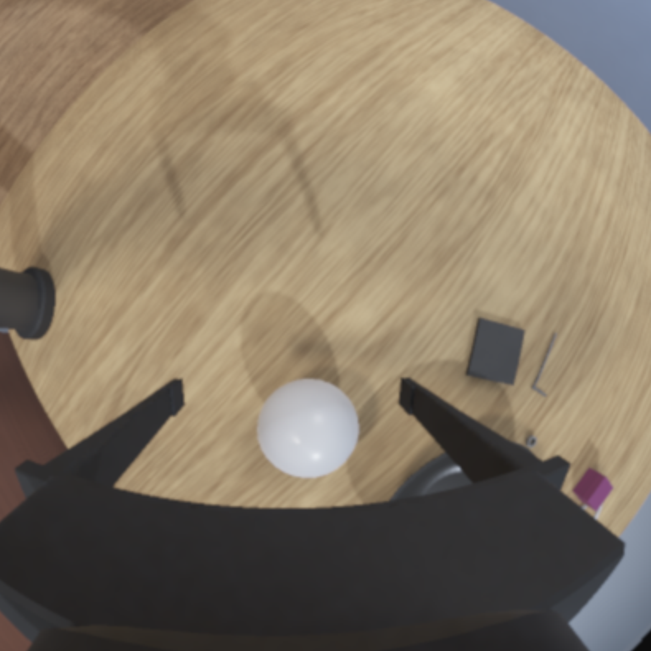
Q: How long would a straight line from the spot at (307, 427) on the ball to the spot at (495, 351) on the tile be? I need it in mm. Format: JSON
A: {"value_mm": 158}
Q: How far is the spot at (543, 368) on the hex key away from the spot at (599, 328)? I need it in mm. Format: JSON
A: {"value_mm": 87}
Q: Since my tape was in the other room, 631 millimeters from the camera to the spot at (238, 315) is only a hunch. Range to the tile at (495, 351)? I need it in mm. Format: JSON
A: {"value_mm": 219}
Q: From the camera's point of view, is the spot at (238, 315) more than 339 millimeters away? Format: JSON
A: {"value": false}
